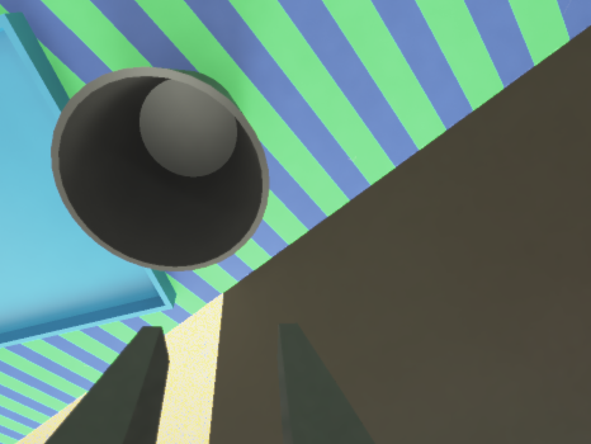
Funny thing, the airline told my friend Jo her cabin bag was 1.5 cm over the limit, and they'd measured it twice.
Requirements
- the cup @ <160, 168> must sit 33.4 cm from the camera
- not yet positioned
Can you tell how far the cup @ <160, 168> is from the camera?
23.2 cm.

